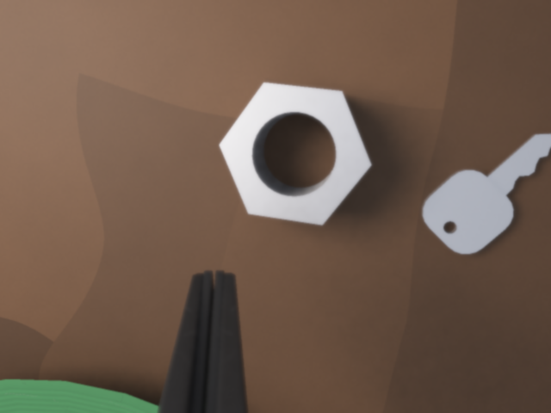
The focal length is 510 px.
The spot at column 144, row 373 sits 19 centimeters from the camera.
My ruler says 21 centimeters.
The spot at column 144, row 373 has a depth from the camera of 21 centimeters.
